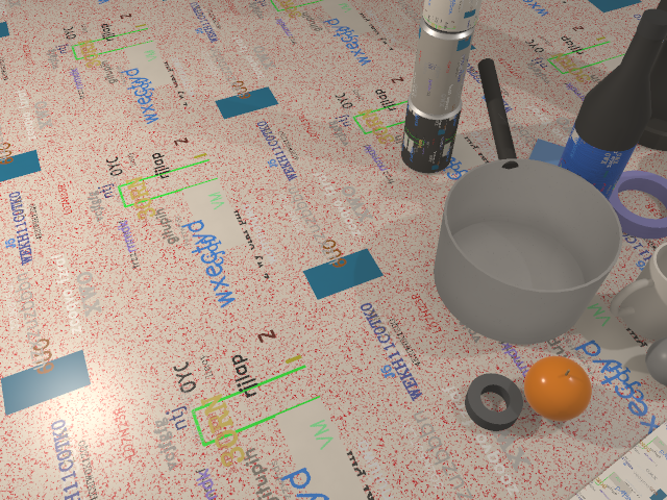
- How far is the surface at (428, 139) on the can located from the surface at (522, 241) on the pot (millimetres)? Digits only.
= 188
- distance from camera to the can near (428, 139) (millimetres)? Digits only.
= 869
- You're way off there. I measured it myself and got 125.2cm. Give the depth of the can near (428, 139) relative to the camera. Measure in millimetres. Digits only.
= 1252
